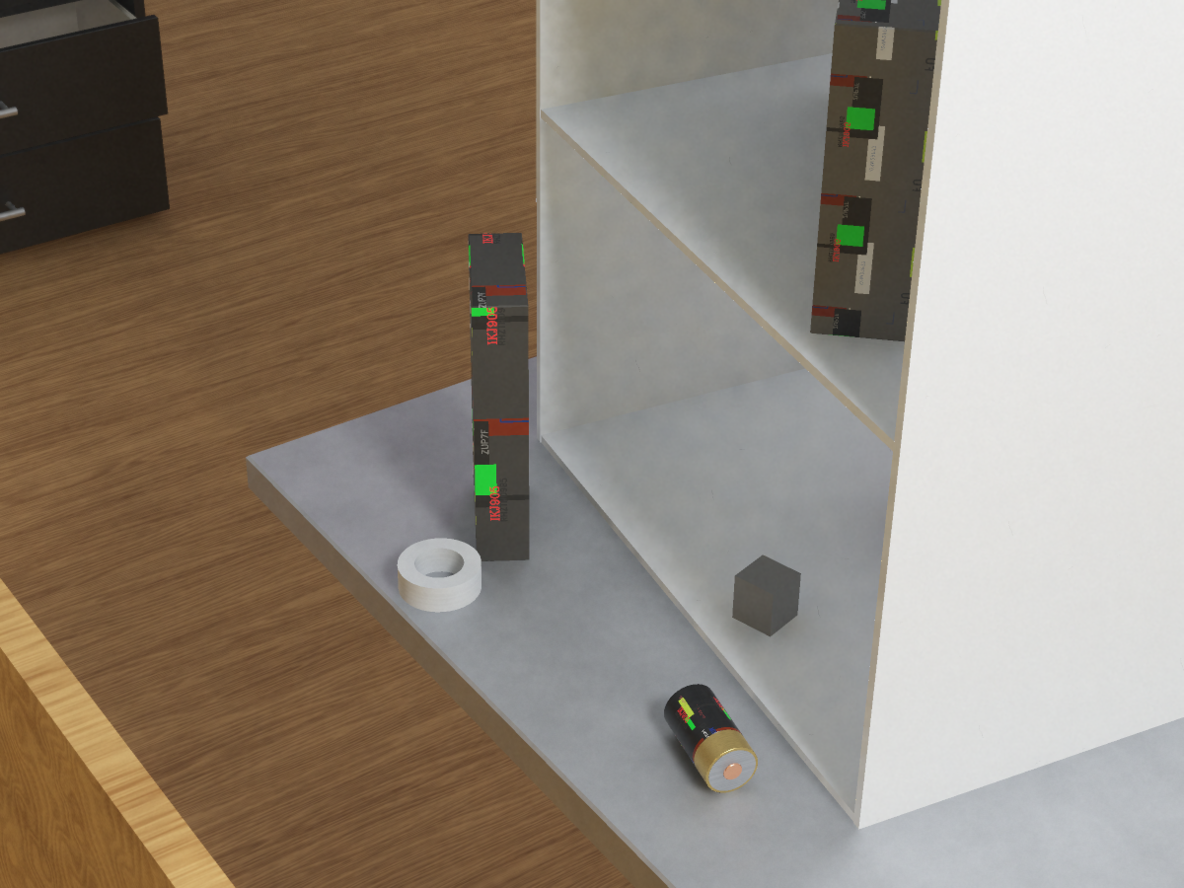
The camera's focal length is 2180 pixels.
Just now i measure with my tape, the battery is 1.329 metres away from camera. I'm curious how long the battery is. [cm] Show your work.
Distance from the camera ≈ 132.9 cm (given)
Edge pixels: (679, 691), (742, 785)
Size in the image = √((742 - 679)² + (785 - 691)²) = 113 px
Actual size = distance from the camera × size in the image / focal length = 132.9 × 113 / 2180 = 6.9 cm
